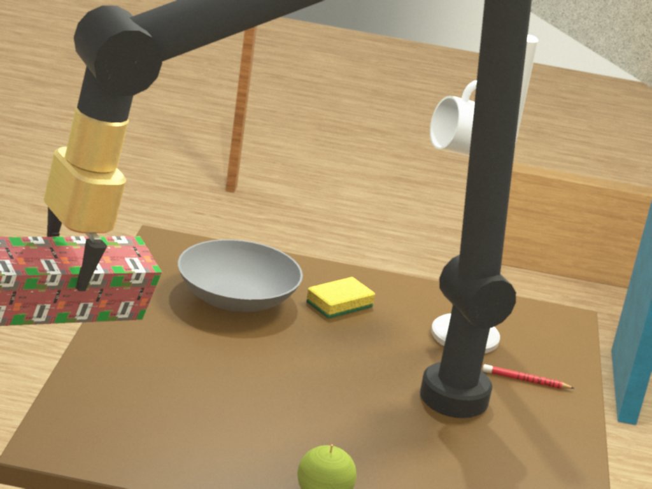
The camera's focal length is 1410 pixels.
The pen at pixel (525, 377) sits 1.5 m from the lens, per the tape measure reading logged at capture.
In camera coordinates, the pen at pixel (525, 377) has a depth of 1.5 m.
